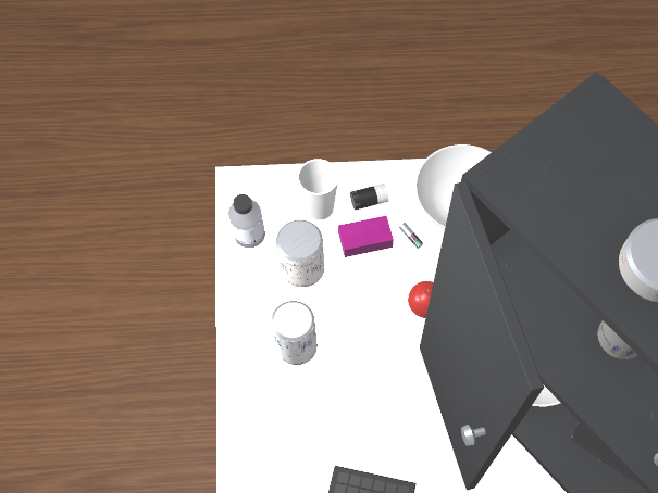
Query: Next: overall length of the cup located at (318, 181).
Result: 0.3 feet
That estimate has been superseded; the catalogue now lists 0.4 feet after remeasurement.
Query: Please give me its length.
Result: 0.4 feet
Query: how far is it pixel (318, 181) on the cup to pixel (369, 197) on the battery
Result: 0.4 feet
